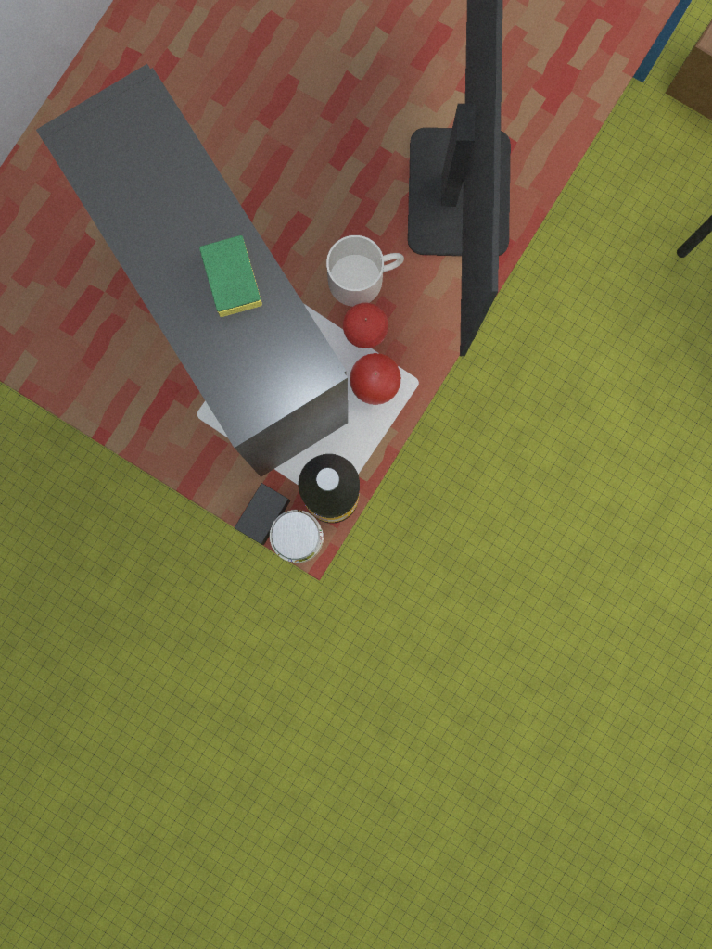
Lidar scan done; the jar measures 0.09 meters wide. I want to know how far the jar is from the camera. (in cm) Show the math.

Physical size = 9.0 cm (as stated)
Opposite edges: (270, 536), (323, 536)
Apparent size = 323 − 270 = 53 px
Focal length ≈ 1060 px
Depth = focal length × physical size / apparent size = 1060 × 9.0 / 53 = 180.0 cm
